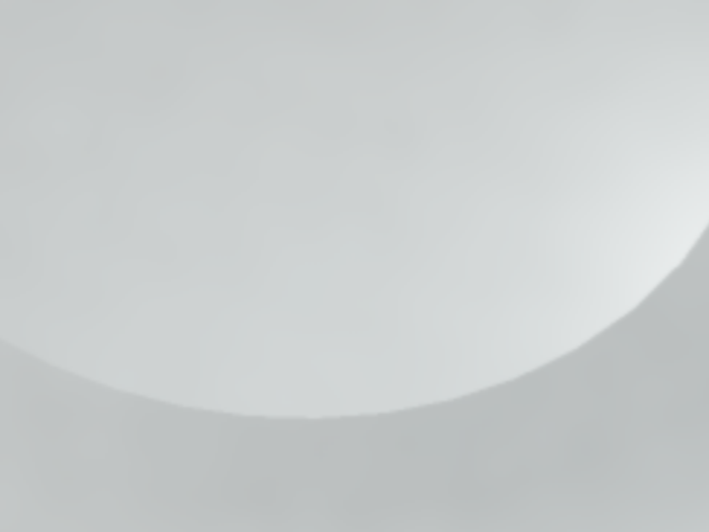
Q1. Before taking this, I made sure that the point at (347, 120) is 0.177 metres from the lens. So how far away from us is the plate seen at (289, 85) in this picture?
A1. Depth: 0.173 metres.

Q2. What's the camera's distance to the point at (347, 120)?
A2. The camera is 0.177 metres from the point at (347, 120).

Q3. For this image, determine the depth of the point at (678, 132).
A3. Depth: 0.175 metres.

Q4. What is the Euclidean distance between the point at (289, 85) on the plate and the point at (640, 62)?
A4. 0.049 metres

